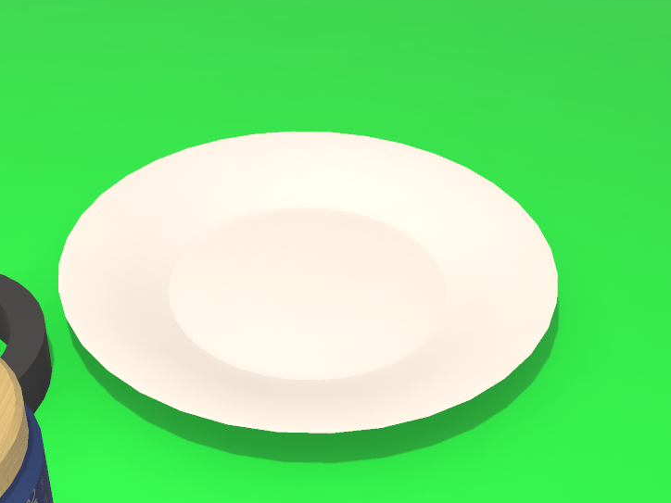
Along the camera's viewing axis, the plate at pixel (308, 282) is 21.4 inches out.
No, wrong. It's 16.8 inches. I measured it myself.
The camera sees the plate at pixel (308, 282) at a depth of 16.8 inches.
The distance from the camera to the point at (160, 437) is 14.3 inches.
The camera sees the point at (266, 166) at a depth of 18.8 inches.
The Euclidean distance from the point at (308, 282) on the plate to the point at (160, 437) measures 3.6 inches.
